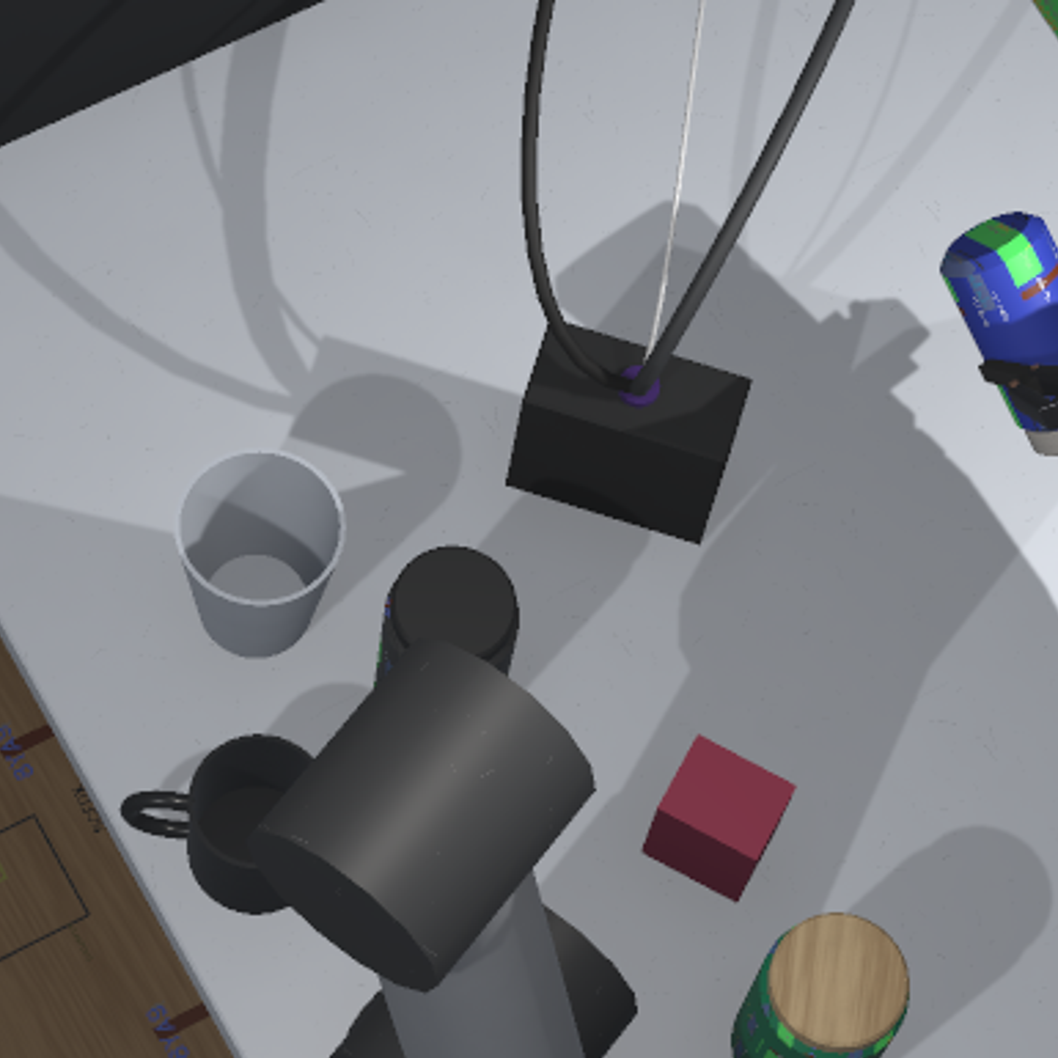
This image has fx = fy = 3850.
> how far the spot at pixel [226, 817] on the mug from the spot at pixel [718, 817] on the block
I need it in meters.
0.27 meters
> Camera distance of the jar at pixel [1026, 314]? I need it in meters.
2.01 meters
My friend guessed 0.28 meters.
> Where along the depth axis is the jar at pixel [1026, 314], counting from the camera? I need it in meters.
2.01 meters
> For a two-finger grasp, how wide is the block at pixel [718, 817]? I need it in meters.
0.06 meters
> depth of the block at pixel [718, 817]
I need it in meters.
2.07 meters
